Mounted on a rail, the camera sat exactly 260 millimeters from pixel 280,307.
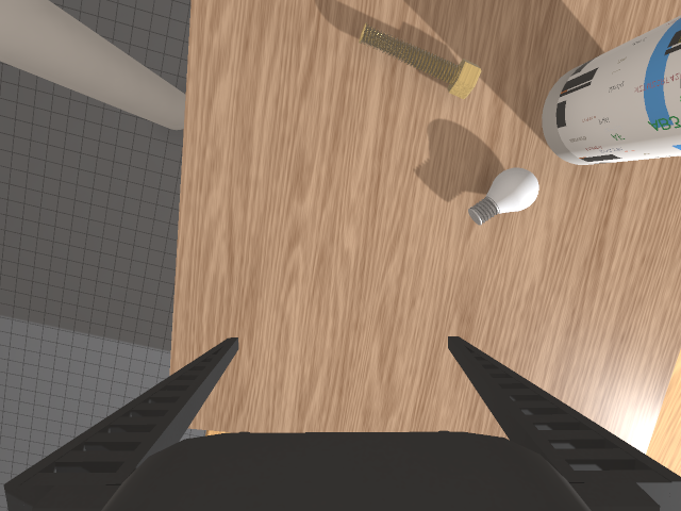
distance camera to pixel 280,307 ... 260 millimeters
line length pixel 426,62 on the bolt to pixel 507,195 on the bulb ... 99 millimeters
